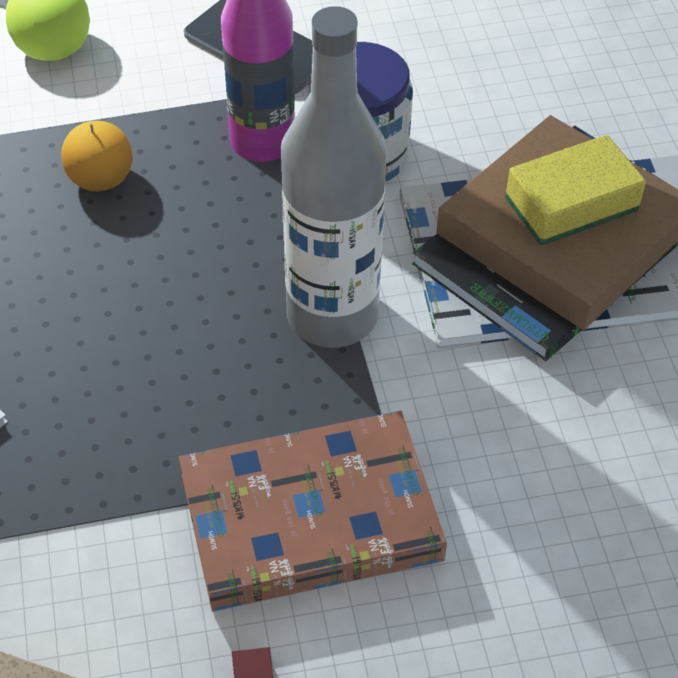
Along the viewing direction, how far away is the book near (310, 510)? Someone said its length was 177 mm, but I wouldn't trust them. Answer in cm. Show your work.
Physical span: about 17.2 cm
Opposite edges: (194, 534), (425, 483)
Span in the image = sqrt((425 - 194)^2 + (534 - 483)^2) = 237 px
Focal length: about 1400 px
Depth = focal length * physical span / span in the image = 1400 * 17.2 / 237 = 101.6 cm
